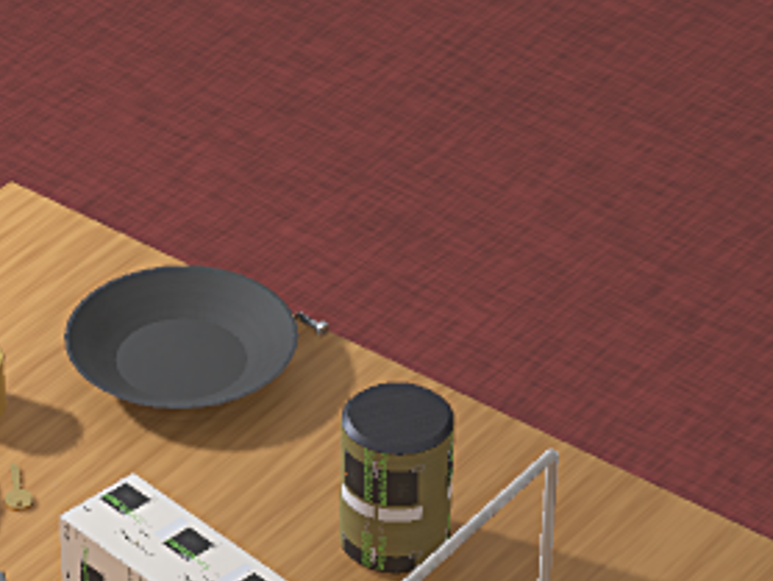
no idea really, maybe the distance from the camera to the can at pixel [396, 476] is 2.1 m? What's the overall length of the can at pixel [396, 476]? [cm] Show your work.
Depth ≈ 259.2 cm
Edge pixels: (391, 571), (400, 382)
Apparent size = sqrt((400 - 391)^2 + (571 - 382)^2) = 189 px
Focal length ≈ 3930 px
Actual size = depth * apparent size / focal length = 259.2 * 189 / 3930 = 12.5 cm
